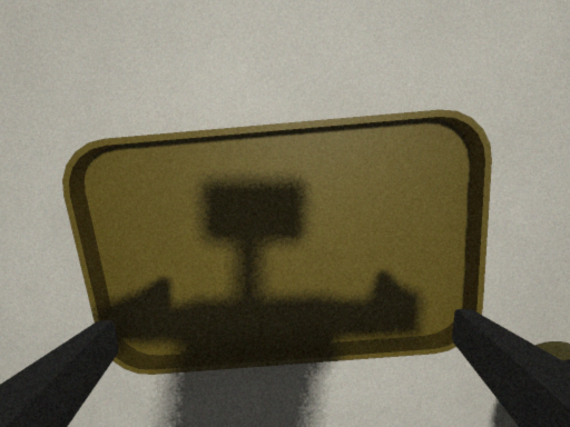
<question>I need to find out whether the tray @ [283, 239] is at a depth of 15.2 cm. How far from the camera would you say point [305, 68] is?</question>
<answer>approx. 15 cm</answer>
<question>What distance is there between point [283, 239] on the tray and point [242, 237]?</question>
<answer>approx. 2.1 cm</answer>
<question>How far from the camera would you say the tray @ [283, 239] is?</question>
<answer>approx. 16.6 cm</answer>
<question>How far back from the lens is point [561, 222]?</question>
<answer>approx. 16.7 cm</answer>
